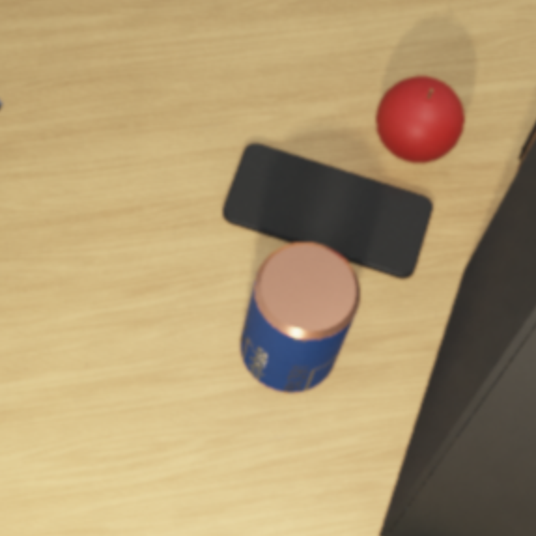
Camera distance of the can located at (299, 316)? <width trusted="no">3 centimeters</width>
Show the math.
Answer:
Physical span ≈ 7.0 cm
Opposite edges: (248, 305), (348, 330)
Apparent span = √((348 - 248)² + (330 - 305)²) = 103 px
Focal length ≈ 1420 px
Depth = focal length × physical span / apparent span = 1420 × 7.0 / 103 = 96.5 cm
